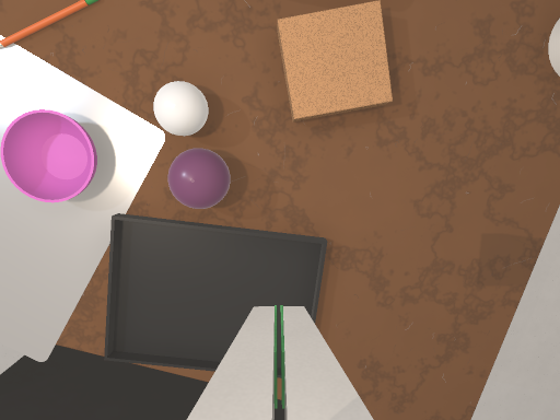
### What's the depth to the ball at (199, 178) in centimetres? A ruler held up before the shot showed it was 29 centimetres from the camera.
29 centimetres

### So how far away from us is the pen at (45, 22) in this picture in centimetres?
~31 centimetres

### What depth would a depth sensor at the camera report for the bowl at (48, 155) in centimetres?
~33 centimetres

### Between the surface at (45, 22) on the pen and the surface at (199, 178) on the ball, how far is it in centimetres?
~21 centimetres

